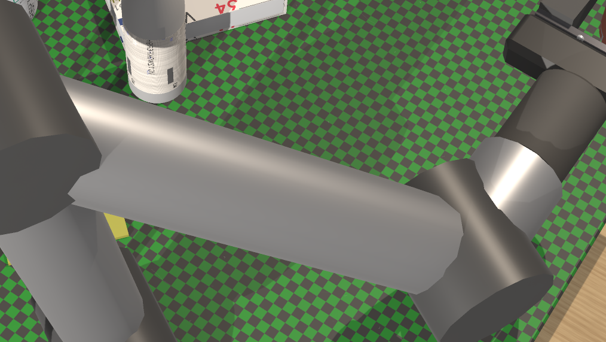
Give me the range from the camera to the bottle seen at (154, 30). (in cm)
About 103.6 centimetres from the camera.
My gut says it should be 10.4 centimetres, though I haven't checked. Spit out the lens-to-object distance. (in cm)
That's 103.6 centimetres.
